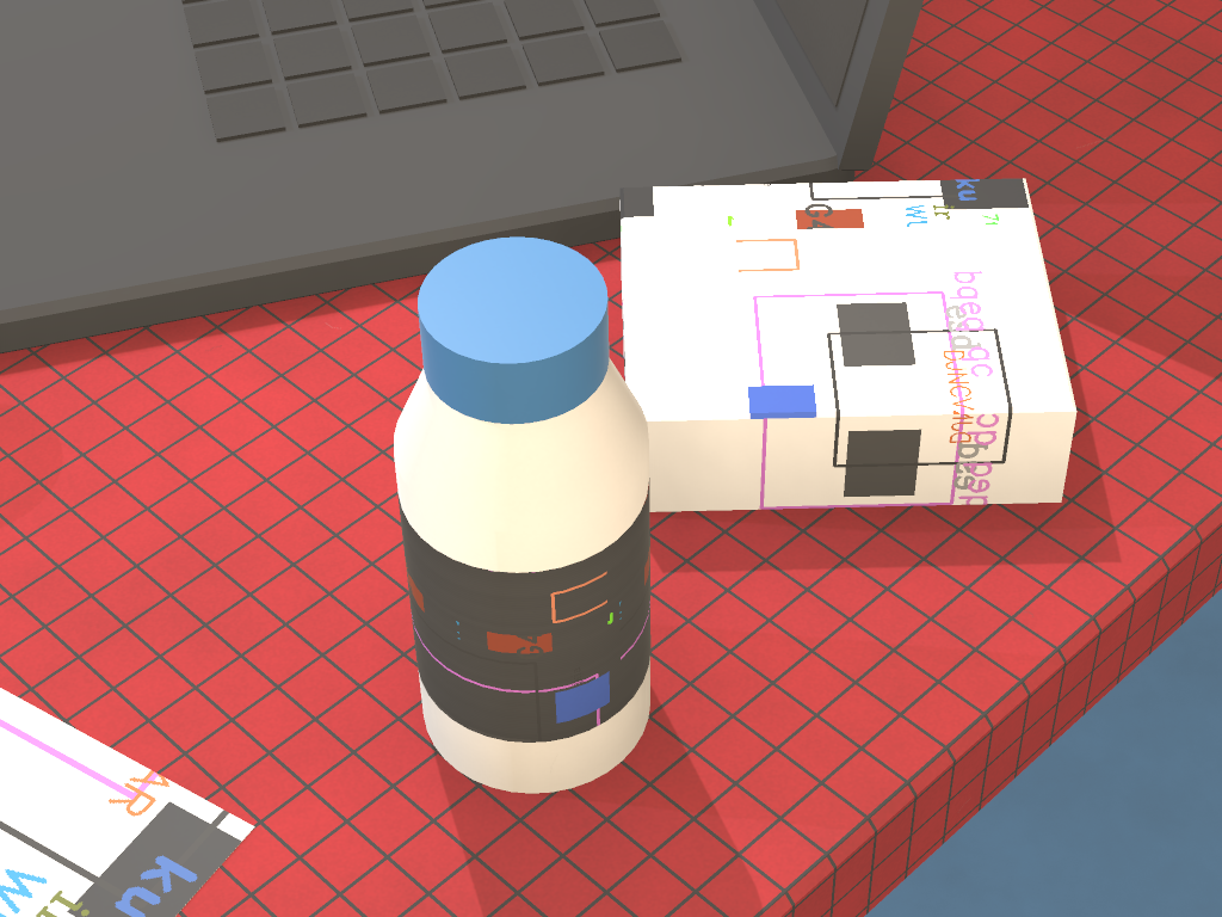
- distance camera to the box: 47.8 cm
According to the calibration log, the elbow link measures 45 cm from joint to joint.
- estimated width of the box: 8.7 cm
